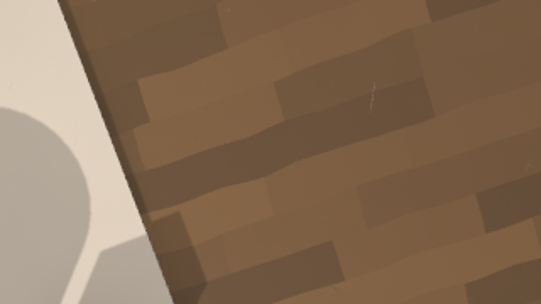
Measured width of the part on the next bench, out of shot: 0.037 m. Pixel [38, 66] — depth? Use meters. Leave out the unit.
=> 0.218
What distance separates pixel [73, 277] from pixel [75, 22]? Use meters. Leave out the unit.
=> 0.101
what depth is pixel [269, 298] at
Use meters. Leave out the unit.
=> 0.242
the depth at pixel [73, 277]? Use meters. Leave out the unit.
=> 0.225
